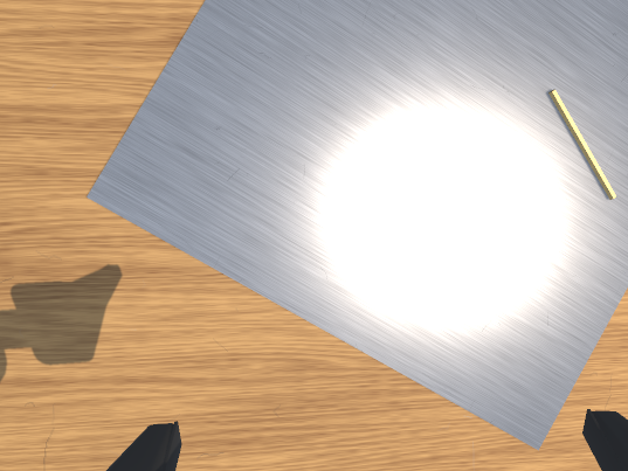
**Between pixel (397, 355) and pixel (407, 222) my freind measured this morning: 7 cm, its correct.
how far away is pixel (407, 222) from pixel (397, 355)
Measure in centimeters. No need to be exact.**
7 cm

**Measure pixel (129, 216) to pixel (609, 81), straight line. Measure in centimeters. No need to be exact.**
27 cm

